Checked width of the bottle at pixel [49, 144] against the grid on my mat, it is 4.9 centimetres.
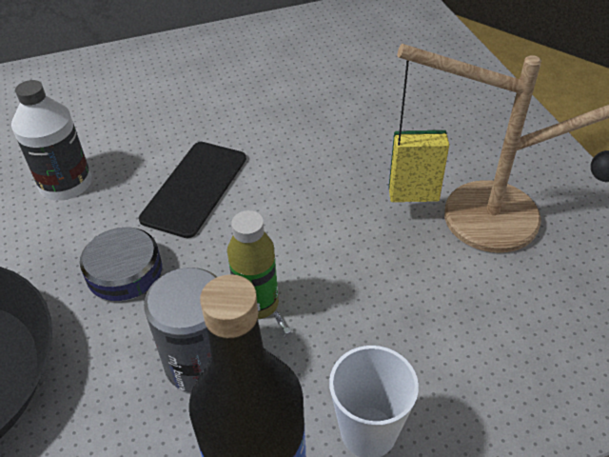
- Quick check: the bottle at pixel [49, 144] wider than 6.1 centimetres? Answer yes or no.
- no
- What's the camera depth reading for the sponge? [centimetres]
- approx. 54.9 centimetres
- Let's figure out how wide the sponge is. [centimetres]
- approx. 4.4 centimetres
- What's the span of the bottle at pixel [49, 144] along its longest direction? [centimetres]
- approx. 11.4 centimetres
